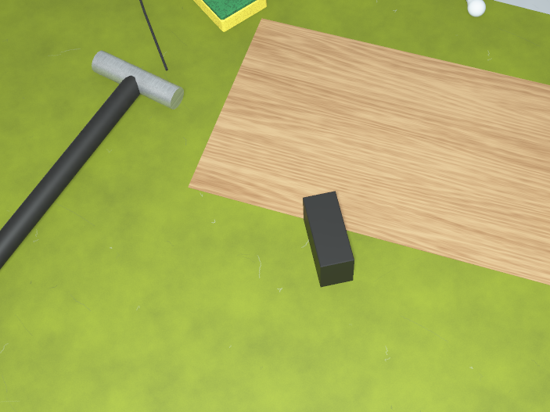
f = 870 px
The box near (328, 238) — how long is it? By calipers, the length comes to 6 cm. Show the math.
True span ≈ 6.0 cm (as stated)
So the length is 6.0 cm.
